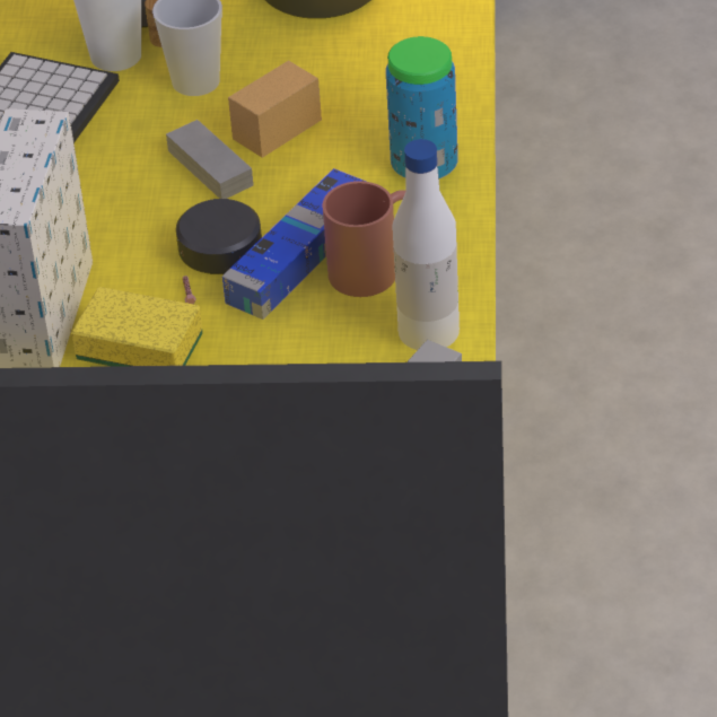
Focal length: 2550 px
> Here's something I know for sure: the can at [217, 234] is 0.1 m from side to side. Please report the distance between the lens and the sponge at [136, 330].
2.81 m
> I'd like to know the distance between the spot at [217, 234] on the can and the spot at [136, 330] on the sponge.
0.18 m
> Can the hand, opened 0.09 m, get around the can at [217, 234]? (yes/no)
no
